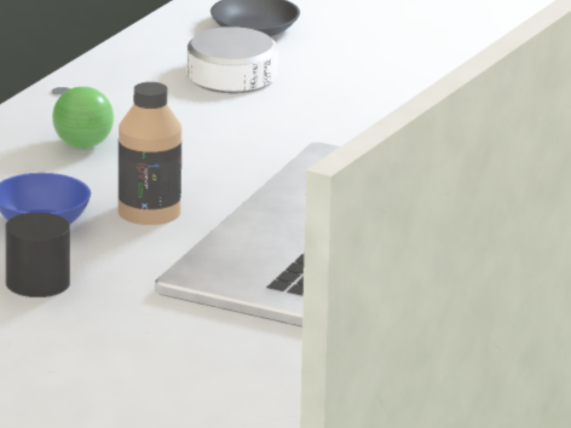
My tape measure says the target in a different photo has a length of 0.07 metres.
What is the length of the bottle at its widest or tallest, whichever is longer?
0.13 metres

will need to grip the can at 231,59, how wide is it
0.08 metres

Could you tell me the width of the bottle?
0.05 metres

